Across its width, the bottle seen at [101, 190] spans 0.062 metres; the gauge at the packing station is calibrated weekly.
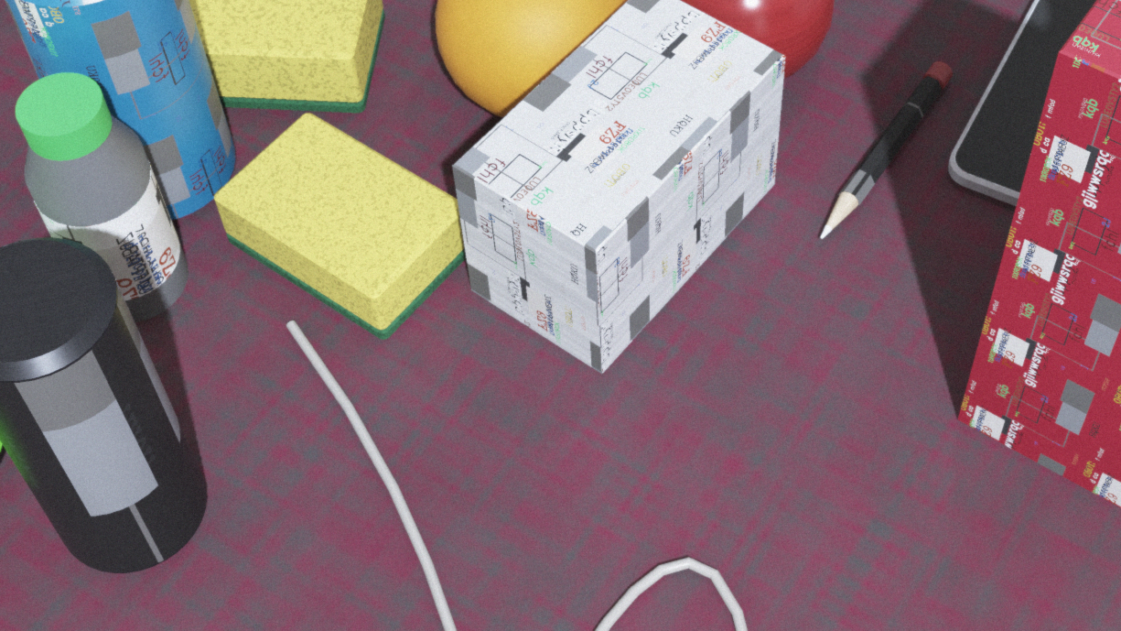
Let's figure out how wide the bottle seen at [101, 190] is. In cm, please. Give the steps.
Actual size: about 6.2 cm (your figure)
Answer: 6.2 cm
